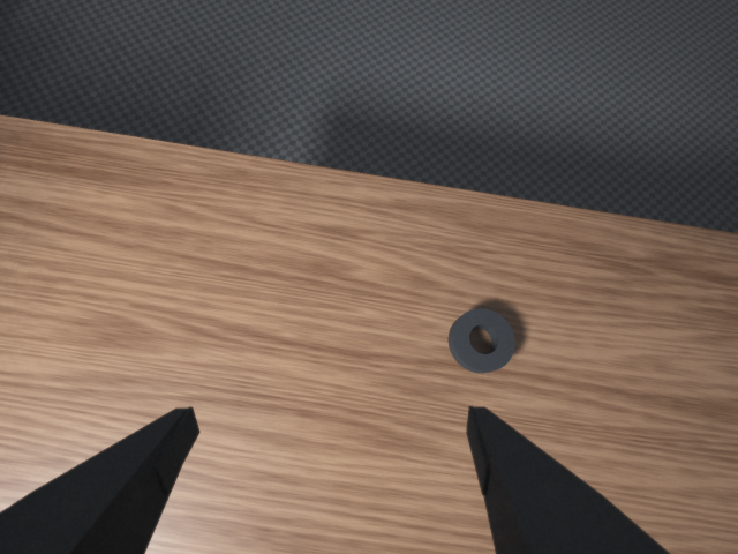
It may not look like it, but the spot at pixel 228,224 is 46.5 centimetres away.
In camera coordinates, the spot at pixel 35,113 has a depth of 129 centimetres.
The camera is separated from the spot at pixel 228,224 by 46.5 centimetres.
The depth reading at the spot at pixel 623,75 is 152.9 centimetres.
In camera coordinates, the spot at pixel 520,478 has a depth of 7.7 centimetres.
